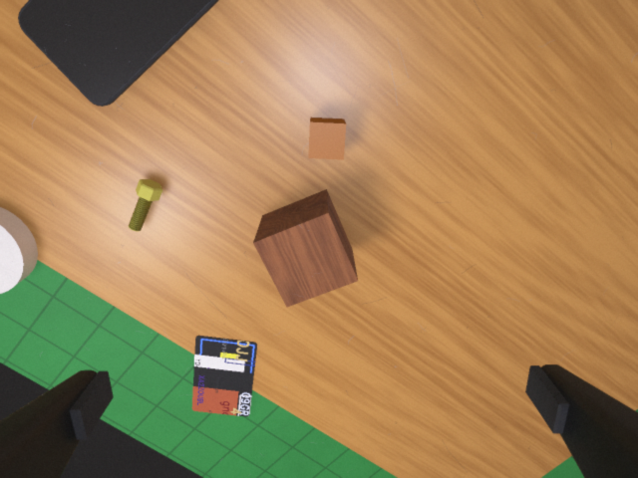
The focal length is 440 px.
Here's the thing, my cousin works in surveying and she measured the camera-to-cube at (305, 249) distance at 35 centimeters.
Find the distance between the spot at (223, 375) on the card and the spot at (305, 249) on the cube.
roughly 21 centimeters
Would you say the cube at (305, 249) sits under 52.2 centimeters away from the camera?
yep
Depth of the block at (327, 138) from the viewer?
roughly 35.1 centimeters
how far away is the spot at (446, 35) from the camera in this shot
roughly 34.9 centimeters
